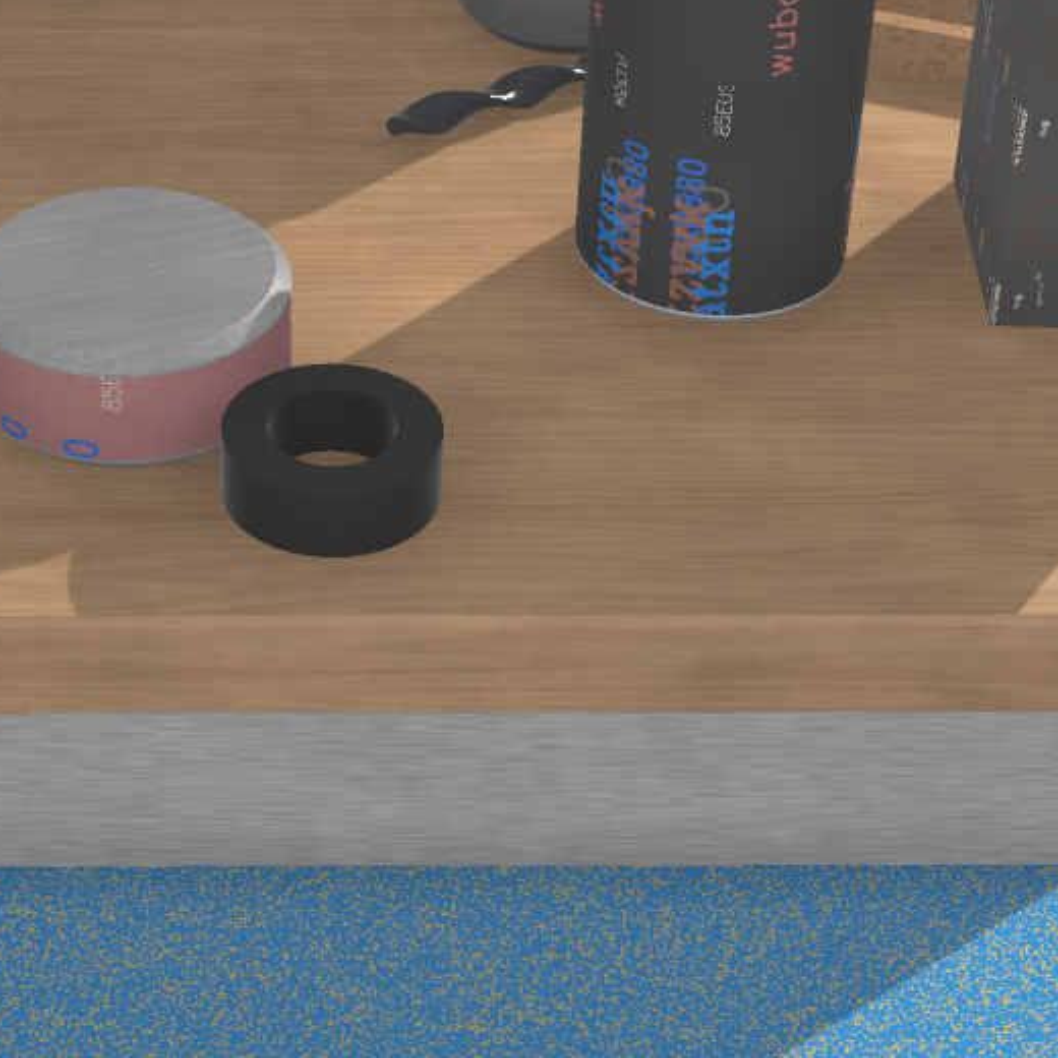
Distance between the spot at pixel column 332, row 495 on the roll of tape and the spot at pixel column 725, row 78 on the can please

15.2 cm

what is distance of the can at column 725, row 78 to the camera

78.8 cm

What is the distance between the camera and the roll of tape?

73.7 cm

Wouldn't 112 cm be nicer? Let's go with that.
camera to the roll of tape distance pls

73.7 cm

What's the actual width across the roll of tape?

5.3 cm

